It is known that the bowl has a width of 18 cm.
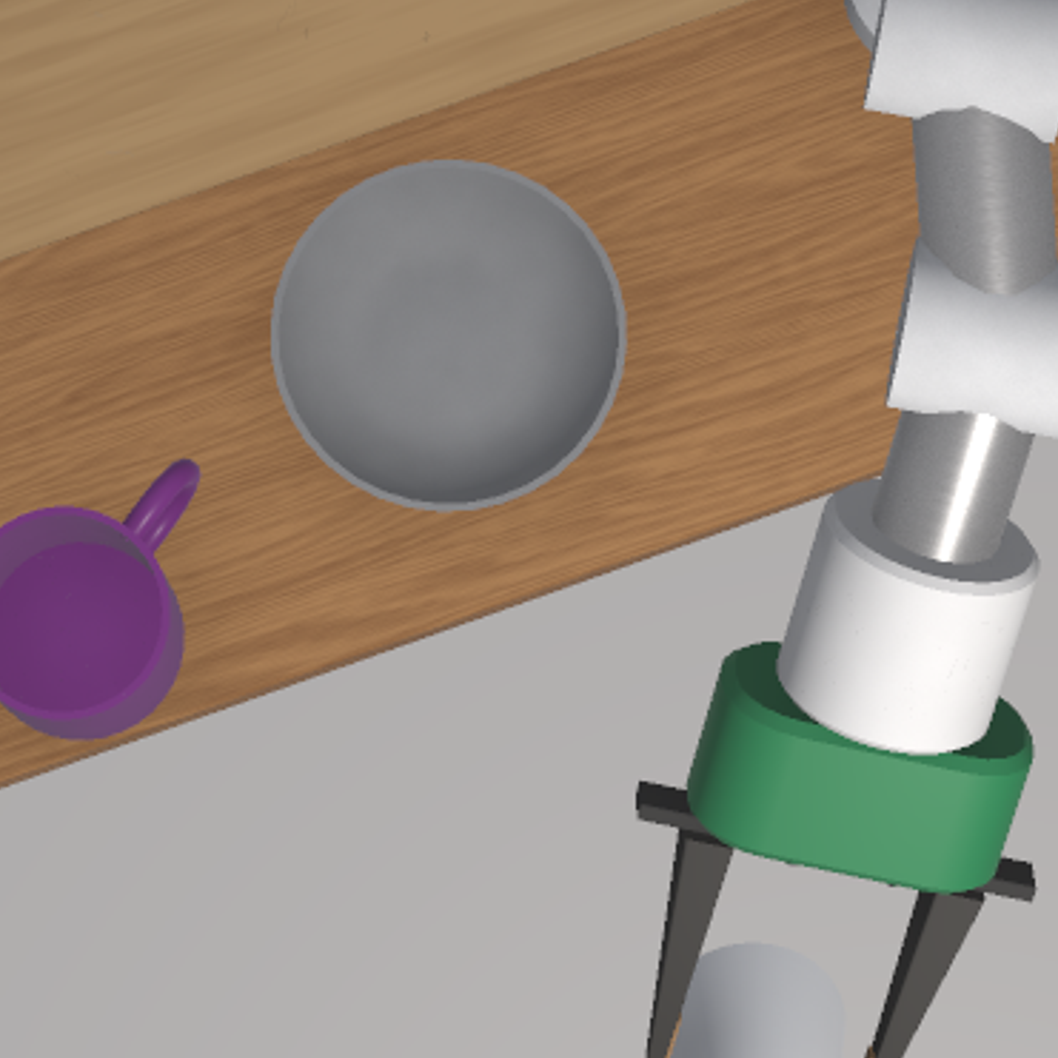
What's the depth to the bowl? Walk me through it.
True span = 18.0 cm (your figure)
Endpoints: (272, 335), (625, 335)
Span in pixels = 625 - 272 = 353 px
Focal length ≈ 5350 px
Depth = focal length * true span / span in pixels = 5350 * 18.0 / 353 = 272.8 cm
